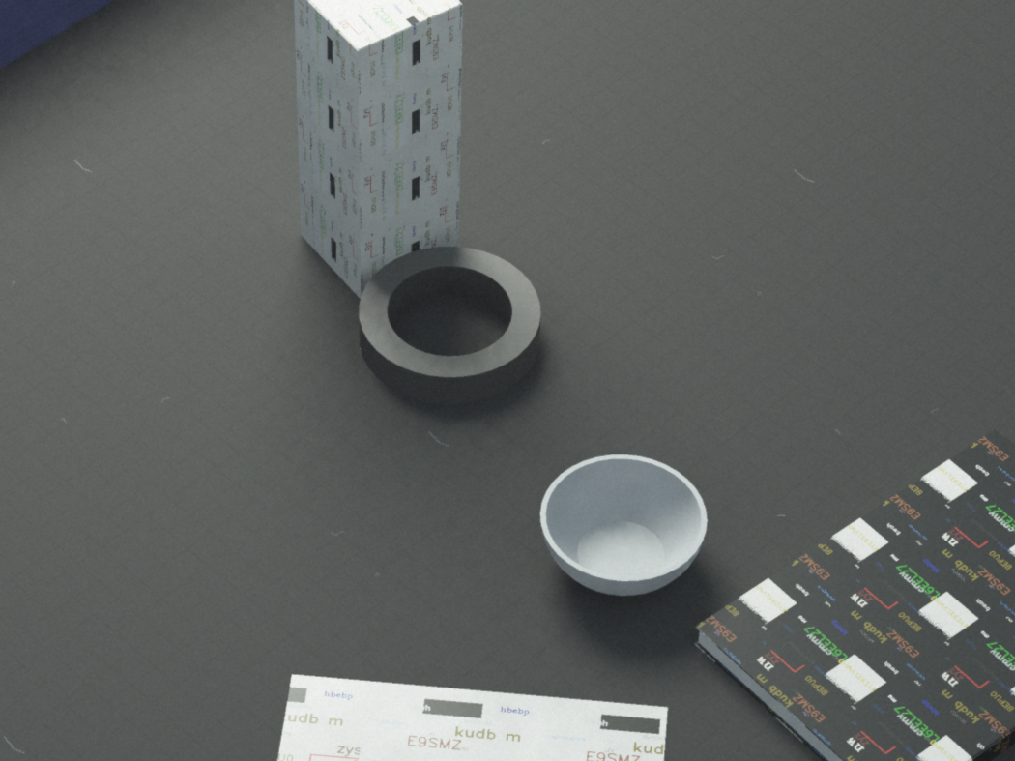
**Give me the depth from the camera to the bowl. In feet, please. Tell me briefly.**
Estimated at 6.6 ft.

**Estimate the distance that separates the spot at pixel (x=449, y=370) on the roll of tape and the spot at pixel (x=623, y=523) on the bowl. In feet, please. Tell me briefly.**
That's roughly 0.5 ft.

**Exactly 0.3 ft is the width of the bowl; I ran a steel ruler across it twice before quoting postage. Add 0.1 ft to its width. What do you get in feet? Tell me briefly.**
That would be 0.4 ft.

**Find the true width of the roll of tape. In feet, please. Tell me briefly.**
0.3 ft

